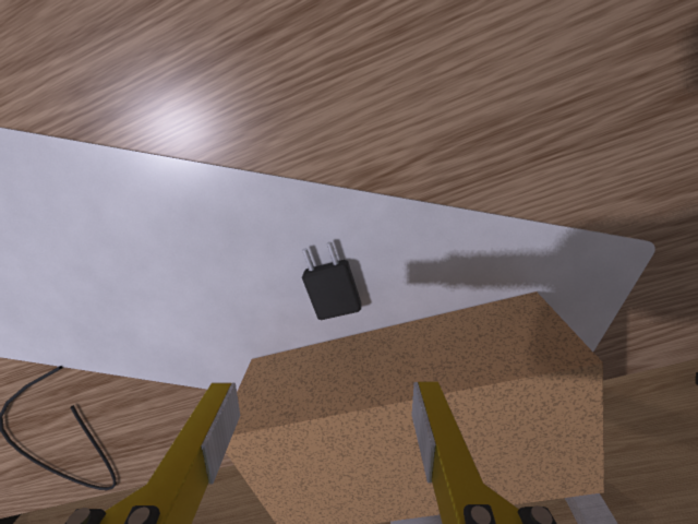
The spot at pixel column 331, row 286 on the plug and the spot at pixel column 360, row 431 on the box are 0.1m apart.
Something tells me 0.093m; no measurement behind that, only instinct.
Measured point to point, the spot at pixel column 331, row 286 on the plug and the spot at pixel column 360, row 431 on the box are 0.1m apart.
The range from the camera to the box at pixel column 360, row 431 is 0.216m.
